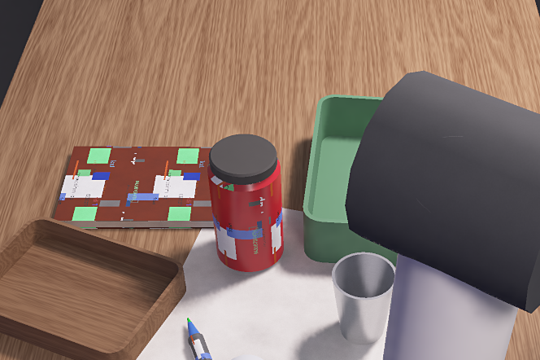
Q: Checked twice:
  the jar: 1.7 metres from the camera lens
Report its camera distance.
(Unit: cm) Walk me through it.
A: Distance from the camera: about 170.0 cm, as given
Answer: 170.0 cm
